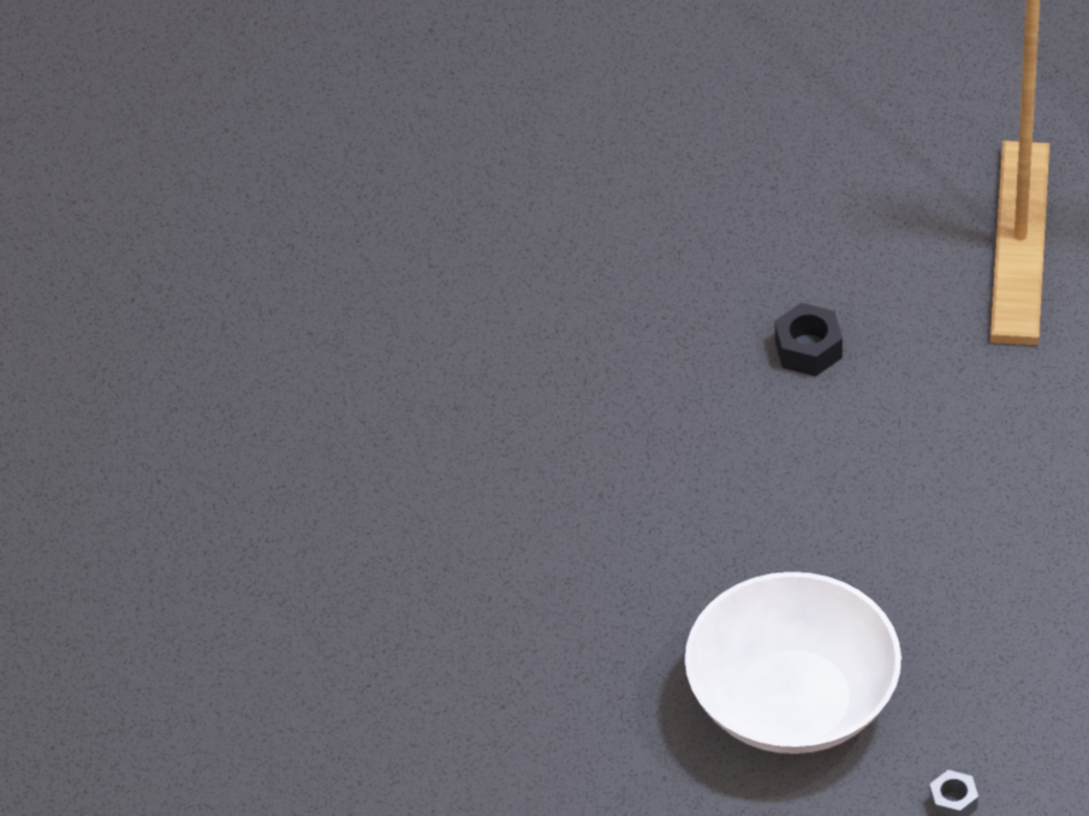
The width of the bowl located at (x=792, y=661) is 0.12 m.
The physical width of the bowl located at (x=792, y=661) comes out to 0.12 m.
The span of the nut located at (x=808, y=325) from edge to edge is 0.04 m.
